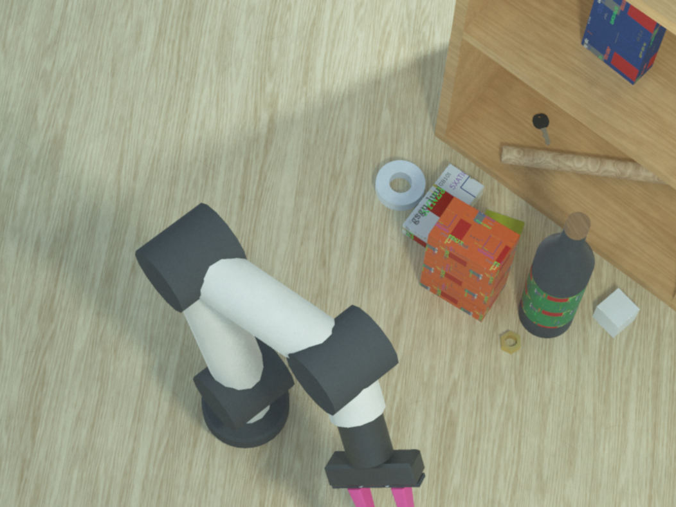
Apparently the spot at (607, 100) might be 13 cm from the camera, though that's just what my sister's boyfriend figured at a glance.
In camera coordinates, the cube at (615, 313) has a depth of 235 cm.
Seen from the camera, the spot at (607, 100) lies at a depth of 217 cm.
